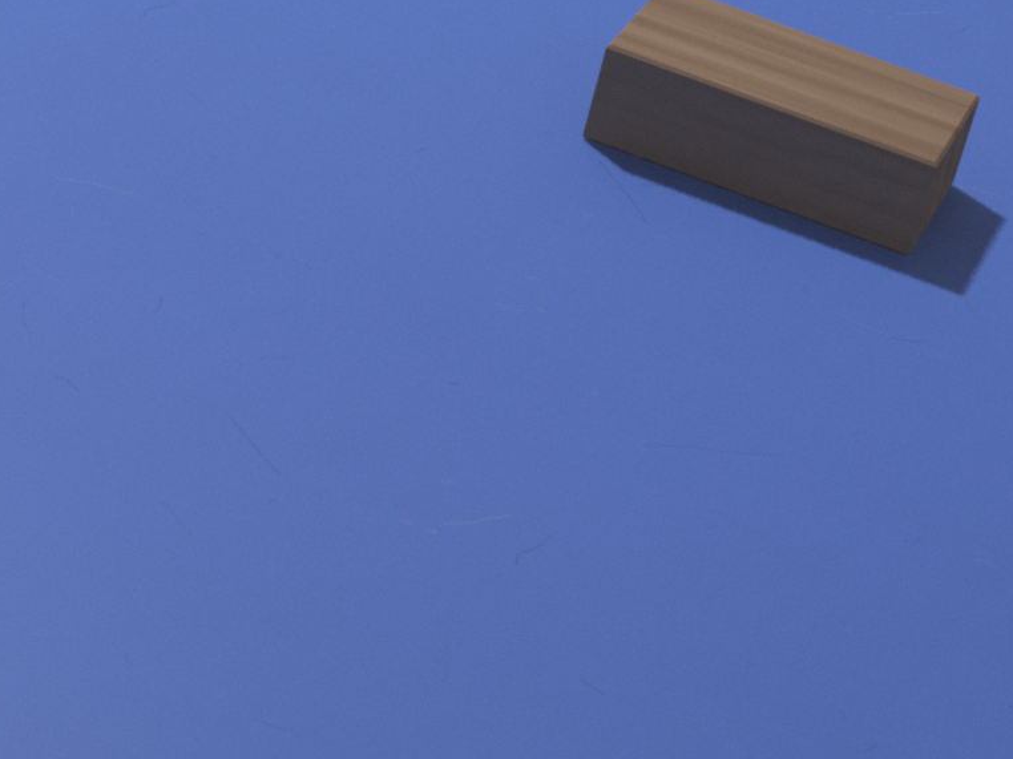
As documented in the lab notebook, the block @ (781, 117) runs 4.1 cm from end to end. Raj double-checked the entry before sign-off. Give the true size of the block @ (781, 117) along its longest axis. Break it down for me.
Actual span ≈ 4.1 cm (your figure)
Answer: 4.1 cm
